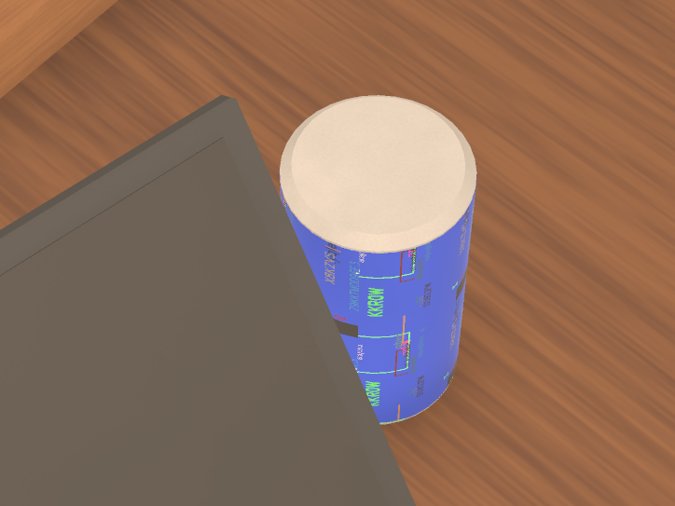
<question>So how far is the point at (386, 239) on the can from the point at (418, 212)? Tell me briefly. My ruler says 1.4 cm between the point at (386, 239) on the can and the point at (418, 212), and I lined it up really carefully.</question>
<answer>Based on your figure, 1.4 cm.</answer>
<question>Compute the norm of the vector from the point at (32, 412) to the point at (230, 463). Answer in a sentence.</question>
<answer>It comes to 6.9 cm.</answer>
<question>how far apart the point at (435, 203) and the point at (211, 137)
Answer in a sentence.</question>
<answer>I get 8.8 cm.</answer>
